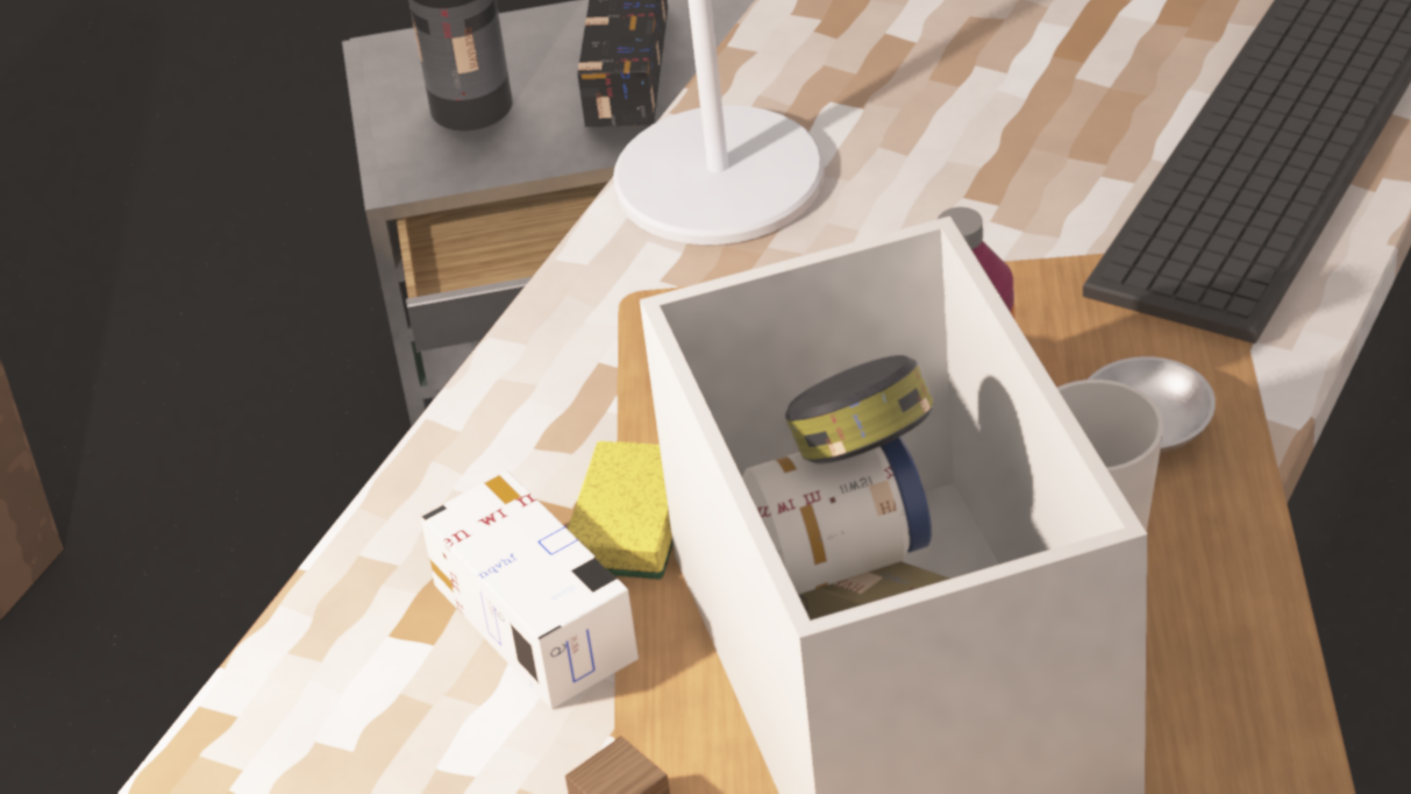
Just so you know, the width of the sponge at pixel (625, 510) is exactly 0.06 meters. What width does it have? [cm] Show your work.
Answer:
Physical size = 6.0 cm (given)
There's nothing to calculate: the width is 6.0 cm.
